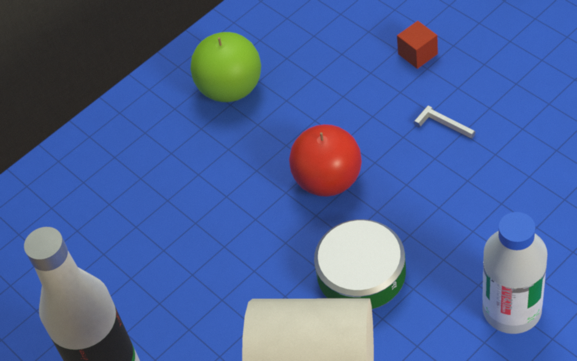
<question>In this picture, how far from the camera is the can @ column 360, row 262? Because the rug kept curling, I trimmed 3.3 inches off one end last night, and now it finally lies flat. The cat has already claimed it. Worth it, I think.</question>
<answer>Roughly 44.1 inches.</answer>
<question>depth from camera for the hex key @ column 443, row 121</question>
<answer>That's 49 inches.</answer>
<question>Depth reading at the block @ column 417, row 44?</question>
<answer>Depth: 50.4 inches.</answer>
